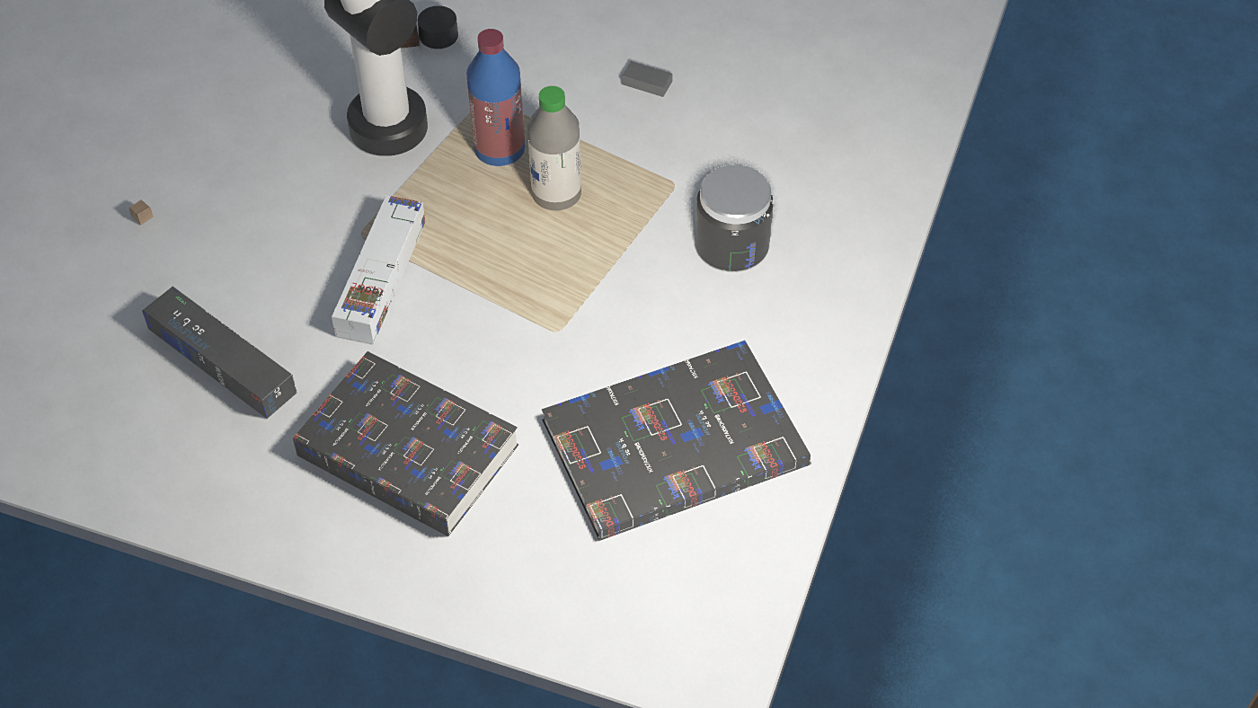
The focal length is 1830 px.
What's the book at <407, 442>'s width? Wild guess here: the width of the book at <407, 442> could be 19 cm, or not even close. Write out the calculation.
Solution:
Depth ≈ 196.1 cm
Opposite edges: (376, 497), (436, 385)
Span in pixels = √((436 − 376)² + (497 − 385)²) = 127 px
Real span = depth × span in pixels / focal length = 196.1 × 127 / 1830 = 13.6 cm
